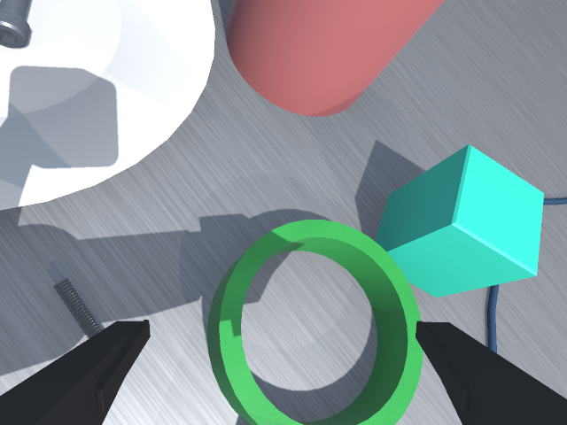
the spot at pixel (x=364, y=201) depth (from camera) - 22.2 centimeters.
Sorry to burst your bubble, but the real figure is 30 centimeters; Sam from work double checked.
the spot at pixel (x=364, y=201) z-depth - 30 centimeters.
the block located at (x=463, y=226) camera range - 21.2 centimeters.
